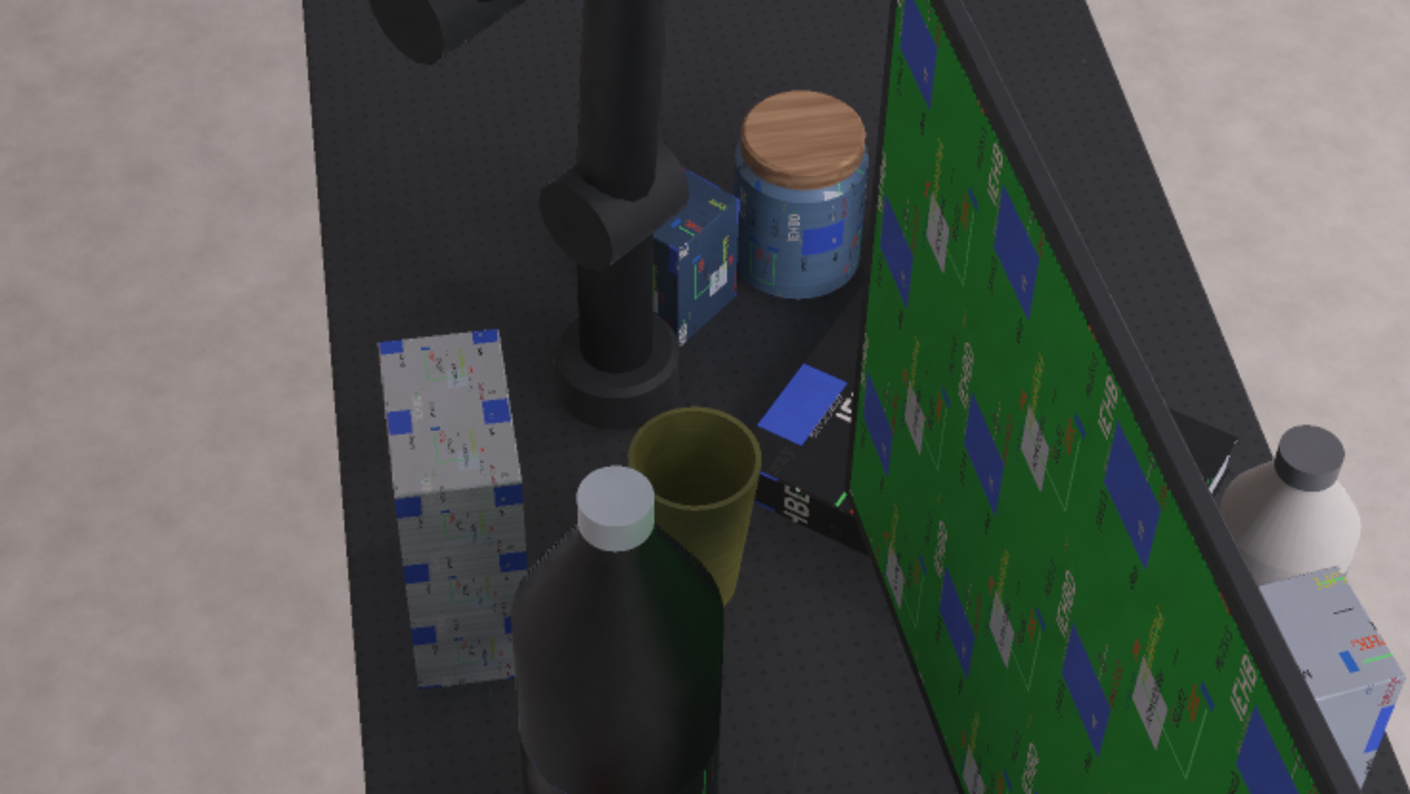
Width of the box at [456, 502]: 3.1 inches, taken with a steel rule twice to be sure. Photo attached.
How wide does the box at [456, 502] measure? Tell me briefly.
The span of the box at [456, 502] from edge to edge is 3.1 inches.
